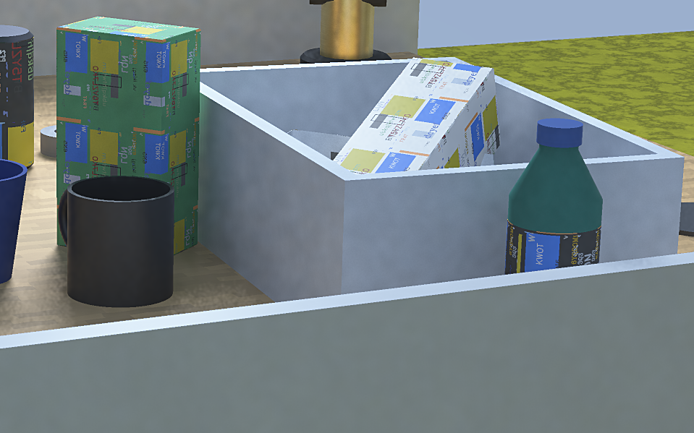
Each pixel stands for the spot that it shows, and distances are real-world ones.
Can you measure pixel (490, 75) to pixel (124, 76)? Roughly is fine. Around 0.3 metres.
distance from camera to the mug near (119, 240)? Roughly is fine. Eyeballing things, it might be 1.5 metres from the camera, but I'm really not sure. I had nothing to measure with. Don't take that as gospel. Approximately 1.6 metres.
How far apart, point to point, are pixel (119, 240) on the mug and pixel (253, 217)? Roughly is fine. Just about 0.1 metres.
